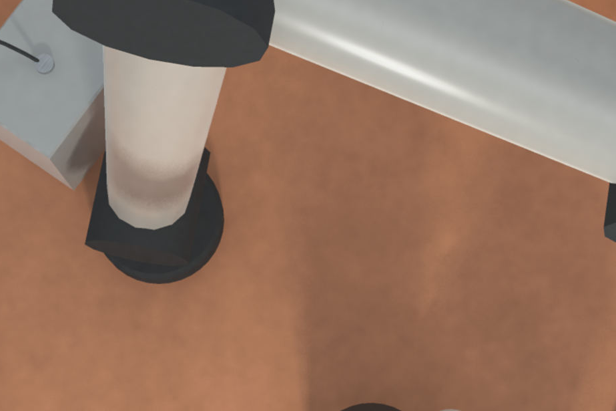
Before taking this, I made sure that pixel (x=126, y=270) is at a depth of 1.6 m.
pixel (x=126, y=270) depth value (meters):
1.6
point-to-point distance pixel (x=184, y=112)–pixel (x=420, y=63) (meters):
0.274
